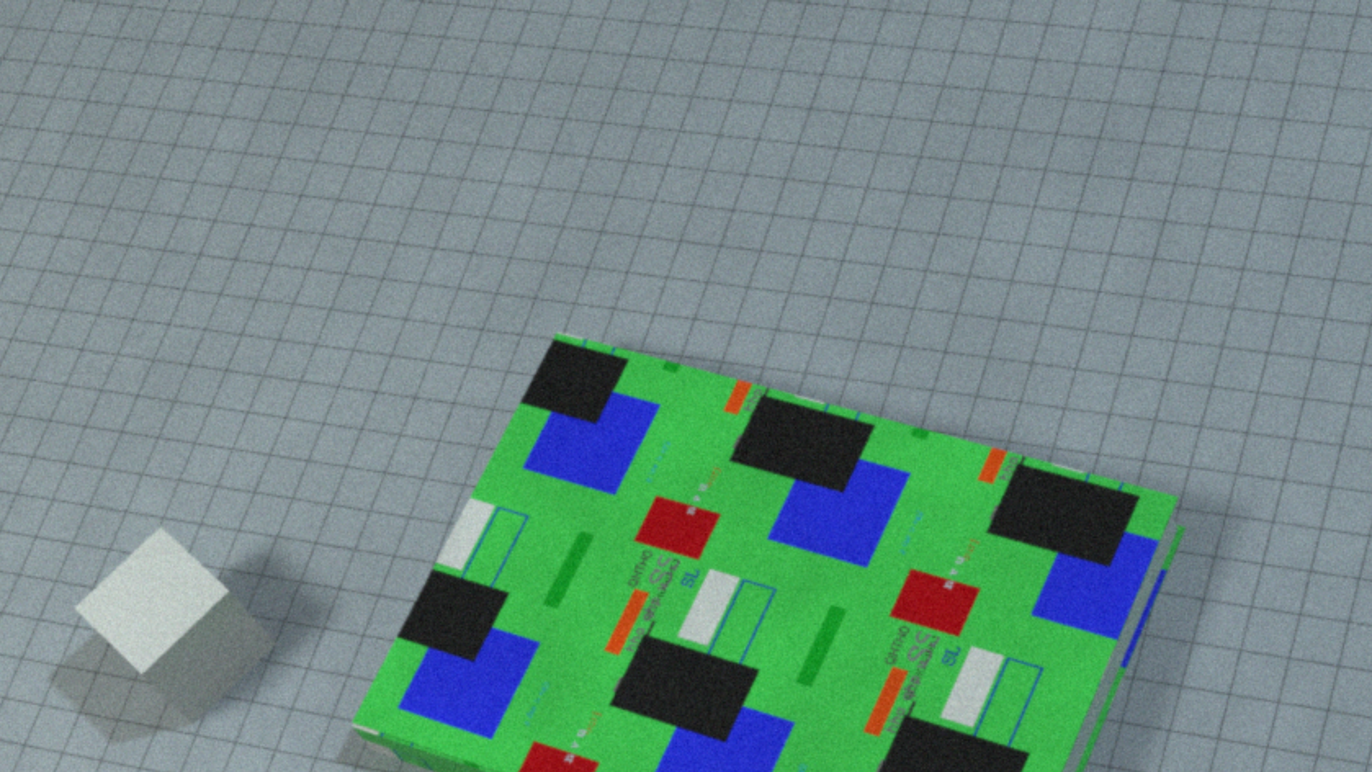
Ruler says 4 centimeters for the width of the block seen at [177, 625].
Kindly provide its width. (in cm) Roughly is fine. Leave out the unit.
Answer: 4
